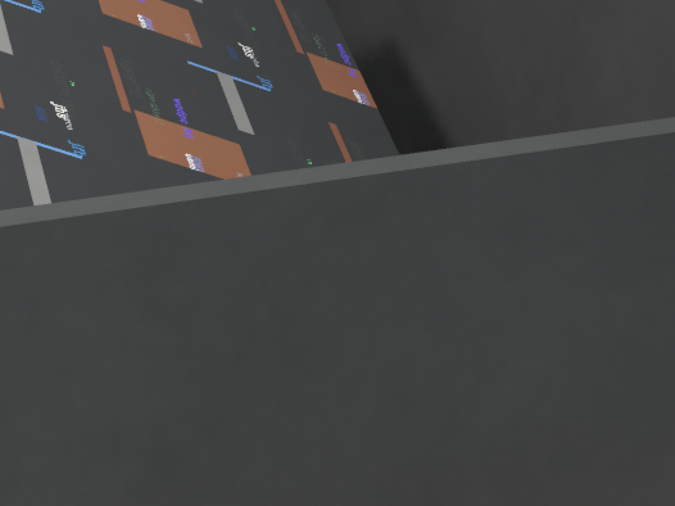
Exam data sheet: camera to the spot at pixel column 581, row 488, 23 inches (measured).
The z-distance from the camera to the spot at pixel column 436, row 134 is 32.4 inches.
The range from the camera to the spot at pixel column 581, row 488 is 23 inches.
